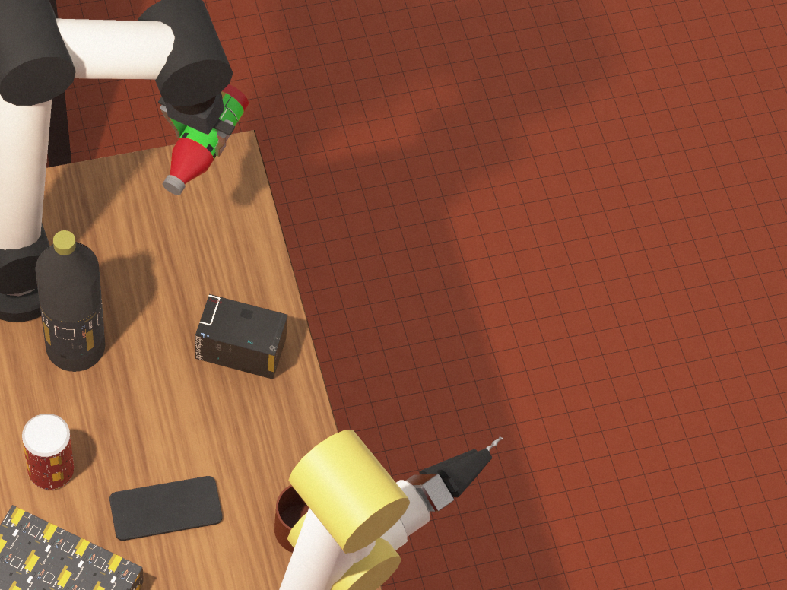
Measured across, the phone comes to 0.07 metres.
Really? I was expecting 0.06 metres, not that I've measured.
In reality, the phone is 0.07 metres wide.
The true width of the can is 0.06 metres.
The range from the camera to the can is 2.99 metres.
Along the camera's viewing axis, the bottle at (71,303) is 3.01 metres out.
